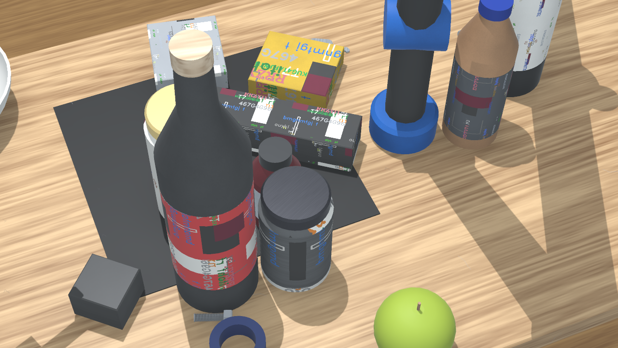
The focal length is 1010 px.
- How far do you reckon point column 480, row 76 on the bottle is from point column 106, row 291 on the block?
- Around 39.4 cm
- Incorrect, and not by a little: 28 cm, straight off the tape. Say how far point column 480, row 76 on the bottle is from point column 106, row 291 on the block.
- 28 cm
